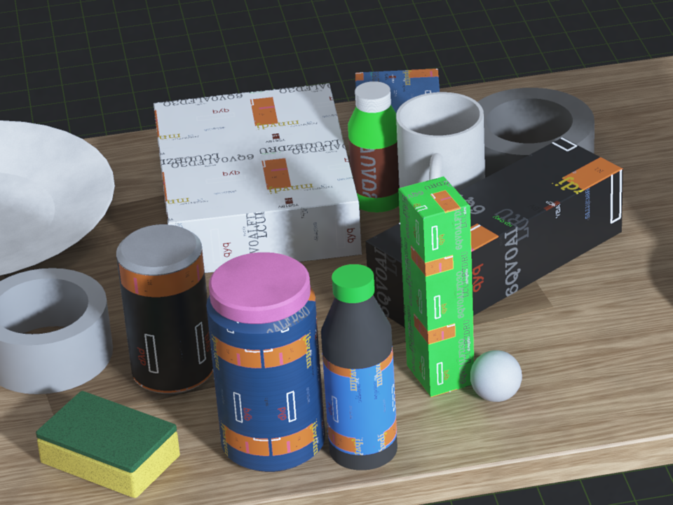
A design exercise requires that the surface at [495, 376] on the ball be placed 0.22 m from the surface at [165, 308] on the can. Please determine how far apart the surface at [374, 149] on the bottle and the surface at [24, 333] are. 0.34 m
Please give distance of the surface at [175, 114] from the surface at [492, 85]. 0.32 m
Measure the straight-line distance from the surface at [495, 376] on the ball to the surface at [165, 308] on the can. 0.26 m
